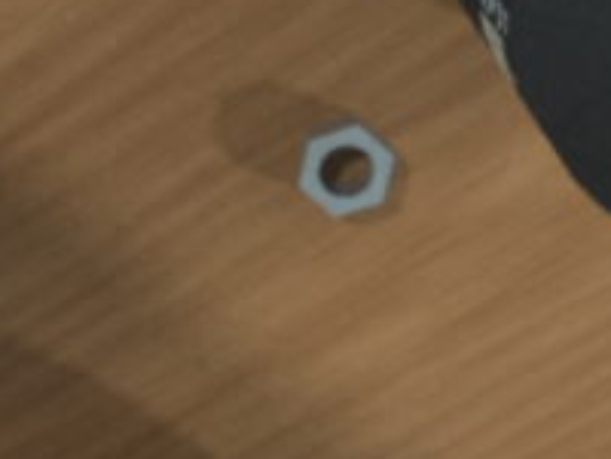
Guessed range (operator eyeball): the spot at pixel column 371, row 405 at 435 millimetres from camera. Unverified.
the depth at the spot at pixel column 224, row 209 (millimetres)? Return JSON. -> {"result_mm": 328}
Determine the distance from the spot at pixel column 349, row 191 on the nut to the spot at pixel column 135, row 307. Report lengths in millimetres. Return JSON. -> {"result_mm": 49}
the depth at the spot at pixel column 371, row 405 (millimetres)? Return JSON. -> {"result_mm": 346}
